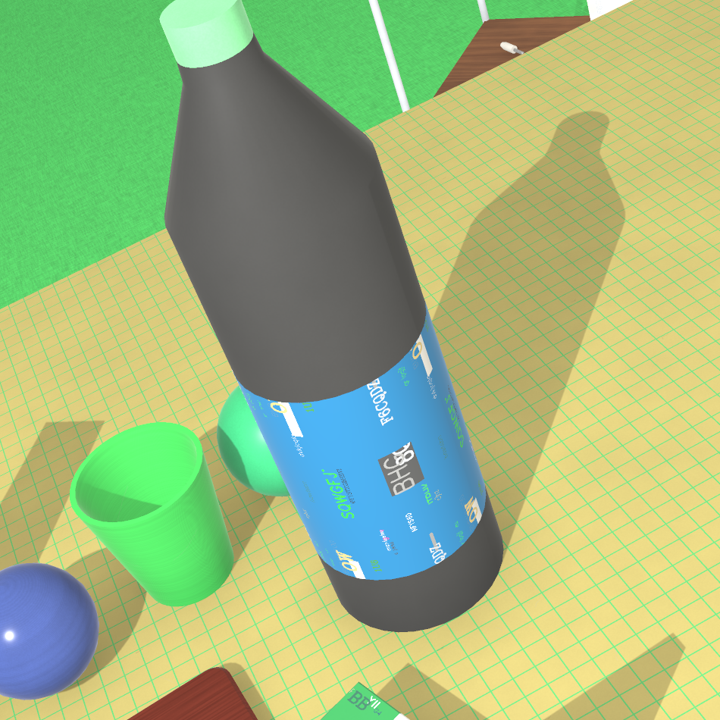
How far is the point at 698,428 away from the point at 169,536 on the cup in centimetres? 27.3 cm
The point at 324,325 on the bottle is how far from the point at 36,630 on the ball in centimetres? 23 cm
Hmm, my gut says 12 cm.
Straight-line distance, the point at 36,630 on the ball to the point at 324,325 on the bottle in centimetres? 23 cm
